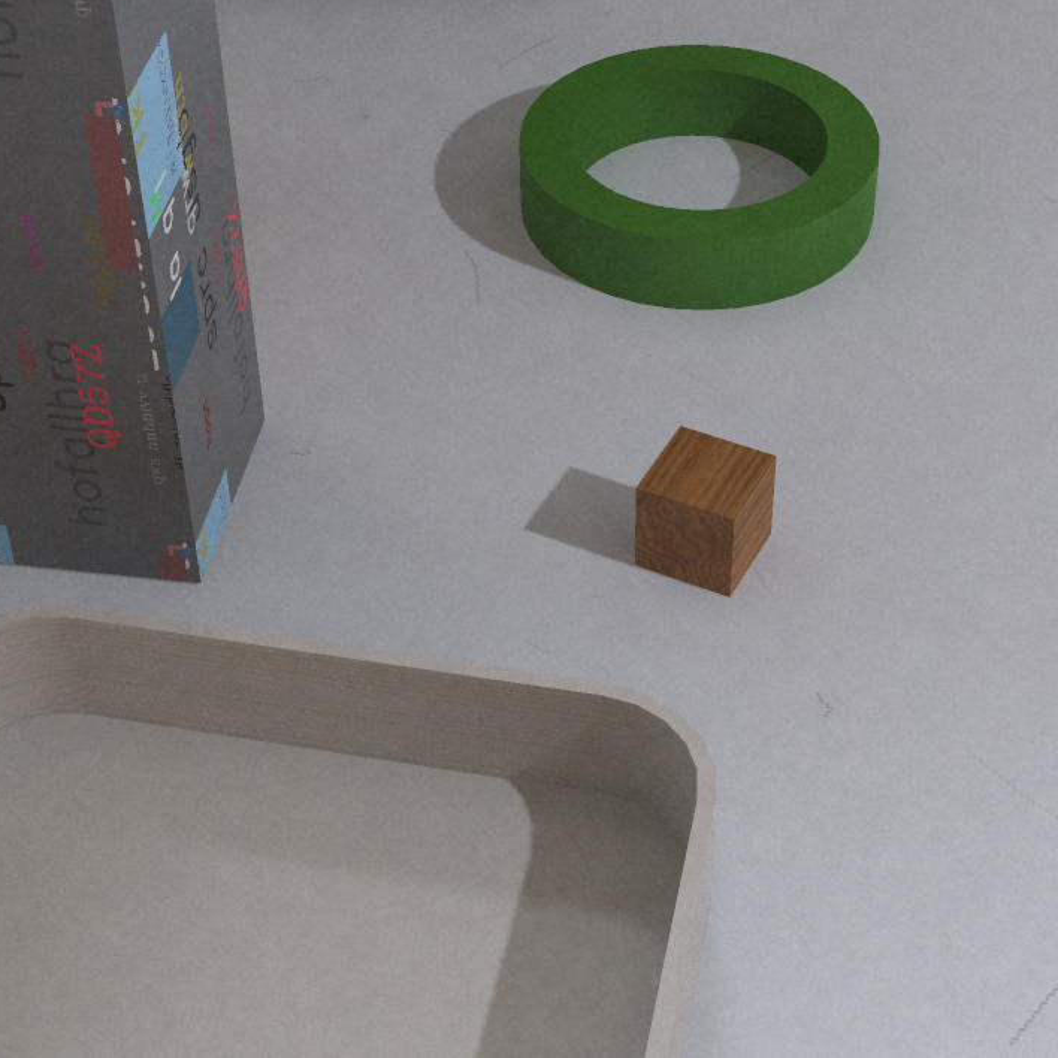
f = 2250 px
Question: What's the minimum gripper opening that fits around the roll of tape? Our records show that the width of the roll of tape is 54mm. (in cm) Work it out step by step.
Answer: True size ≈ 5.4 cm, as given
Answer: 5.4 cm
